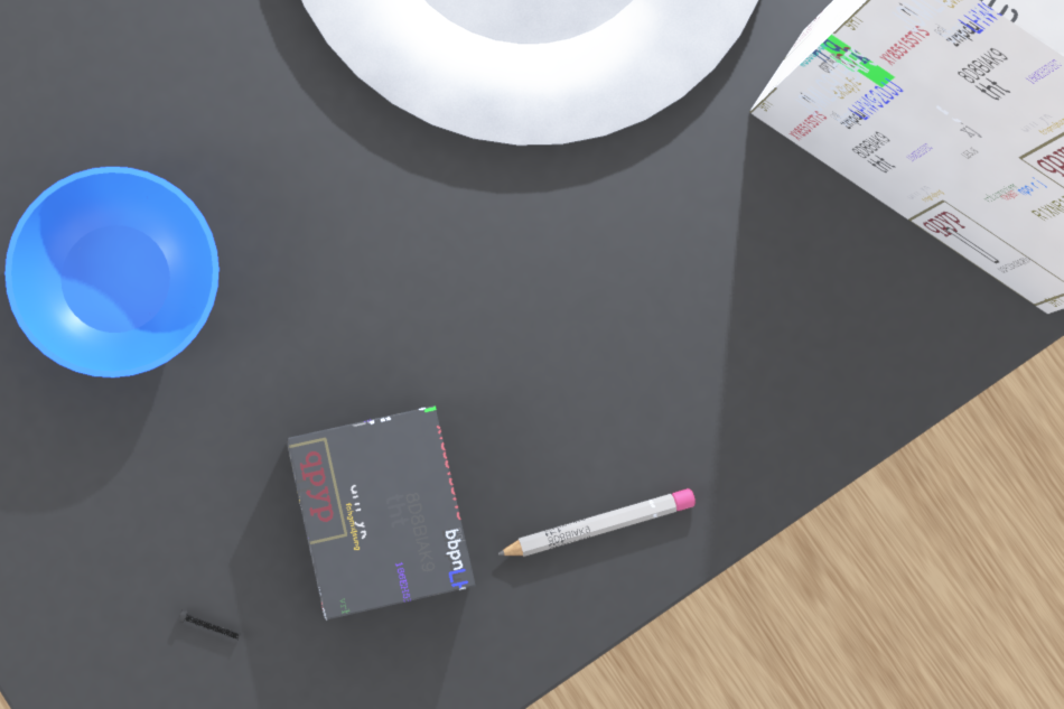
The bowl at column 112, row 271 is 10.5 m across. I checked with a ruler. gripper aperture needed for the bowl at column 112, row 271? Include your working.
10.5 m can't be right, so I'll go by the picture.
Depth ≈ 117.3 cm
Edge pixels: (6, 272), (217, 272)
Span in pixels = 217 - 6 = 211 px
Focal length ≈ 2350 px
Real span = depth · span in pixels / focal length = 117.3 · 211 / 2350 = 10.5 cm
